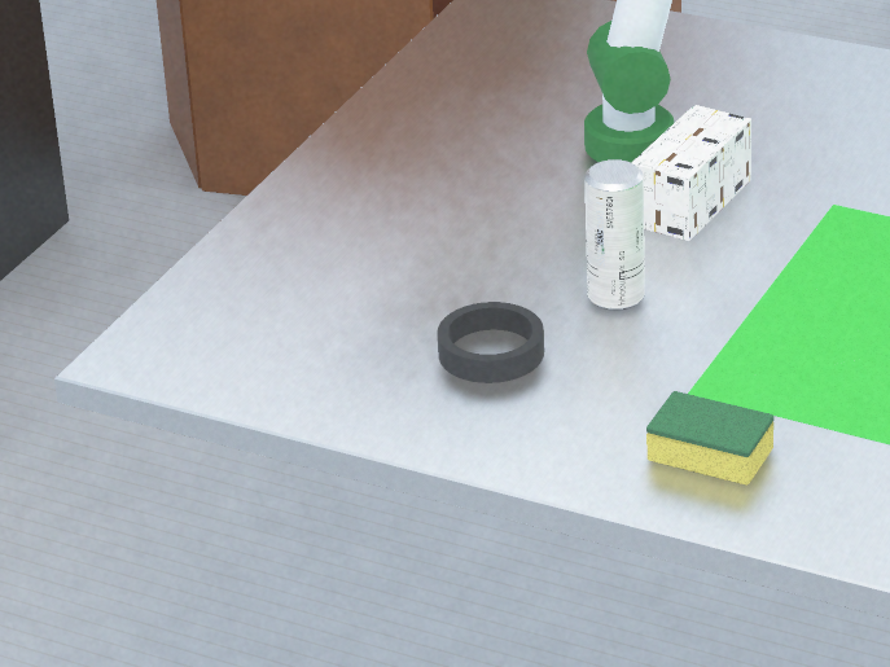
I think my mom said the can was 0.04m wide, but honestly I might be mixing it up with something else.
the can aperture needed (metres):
0.05
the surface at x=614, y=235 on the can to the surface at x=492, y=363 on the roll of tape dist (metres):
0.17
